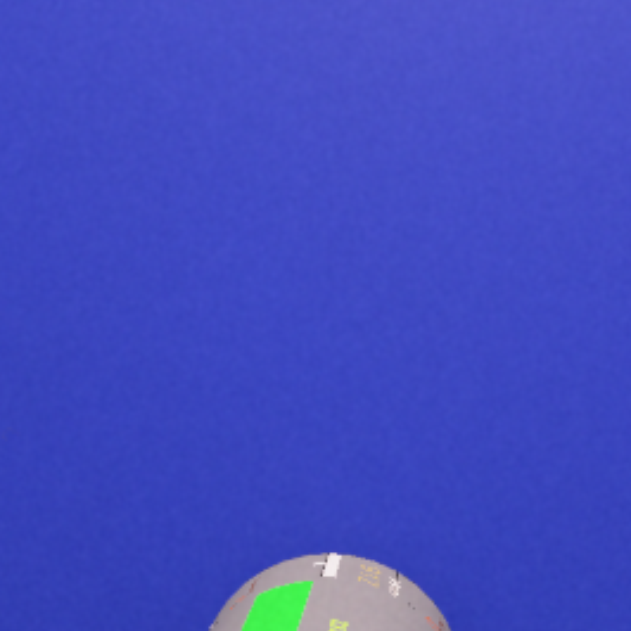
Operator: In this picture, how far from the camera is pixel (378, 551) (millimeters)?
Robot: Approximately 262mm
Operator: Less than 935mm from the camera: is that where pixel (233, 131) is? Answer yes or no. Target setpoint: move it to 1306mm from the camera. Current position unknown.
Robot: Yes
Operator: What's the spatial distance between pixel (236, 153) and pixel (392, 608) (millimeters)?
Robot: Approximately 114mm
